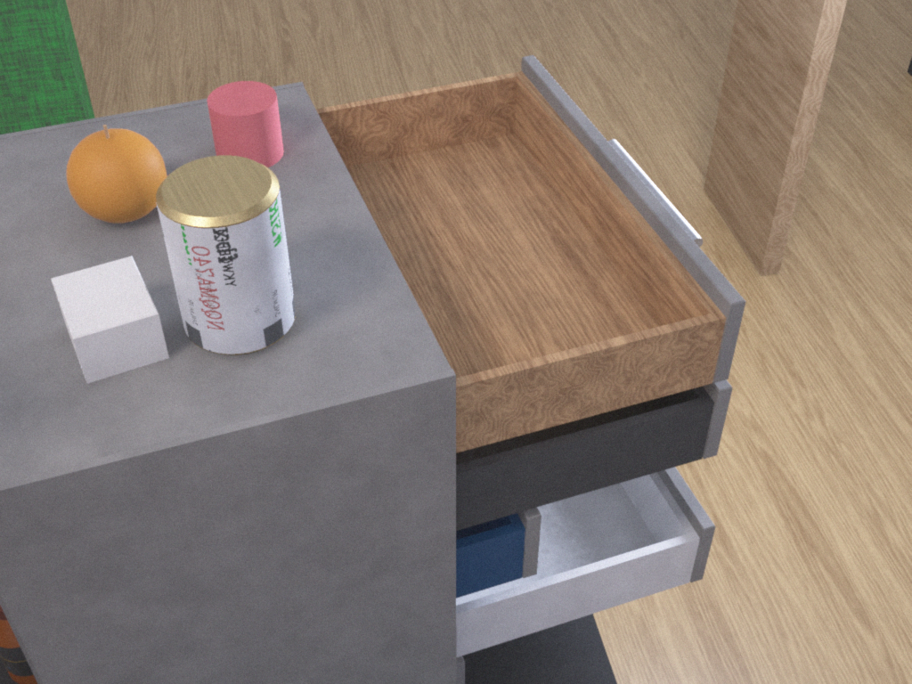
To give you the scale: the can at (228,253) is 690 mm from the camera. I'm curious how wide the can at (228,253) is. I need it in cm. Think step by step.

Distance from the camera ≈ 69.0 cm (your figure)
Edge pixels: (170, 265), (286, 245)
Size in the image = sqrt((286 - 170)^2 + (265 - 245)^2) = 118 px
Focal length ≈ 1110 px
True size = distance from the camera * size in the image / focal length = 69.0 * 118 / 1110 = 7.3 cm
